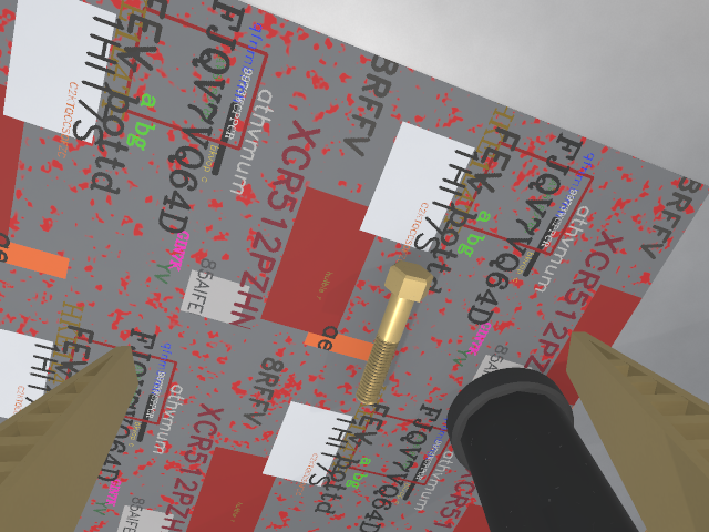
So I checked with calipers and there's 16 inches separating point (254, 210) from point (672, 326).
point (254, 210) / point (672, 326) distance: 16 inches.
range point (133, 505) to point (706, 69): 26 inches.
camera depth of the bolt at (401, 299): 19 inches.
